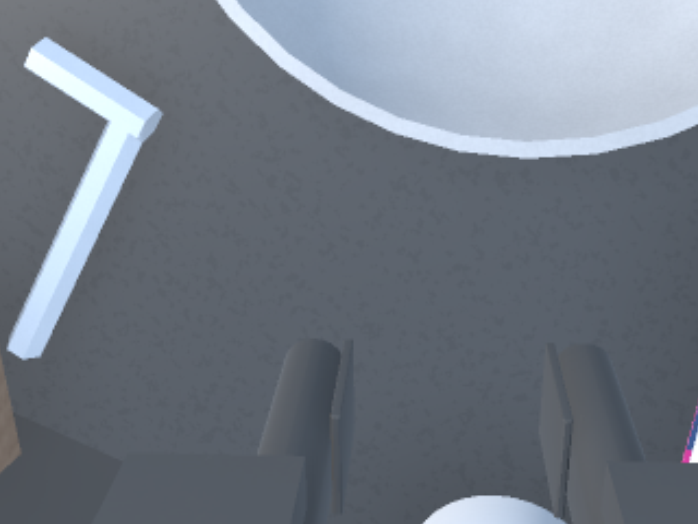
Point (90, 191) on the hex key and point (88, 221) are 0.8 centimetres apart.
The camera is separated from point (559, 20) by 17.3 centimetres.
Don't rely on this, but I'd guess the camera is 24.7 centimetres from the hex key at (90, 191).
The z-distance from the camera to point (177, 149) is 22.4 centimetres.
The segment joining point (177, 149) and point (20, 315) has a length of 6.6 centimetres.
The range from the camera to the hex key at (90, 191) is 22.5 centimetres.
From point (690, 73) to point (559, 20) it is 3.3 centimetres.
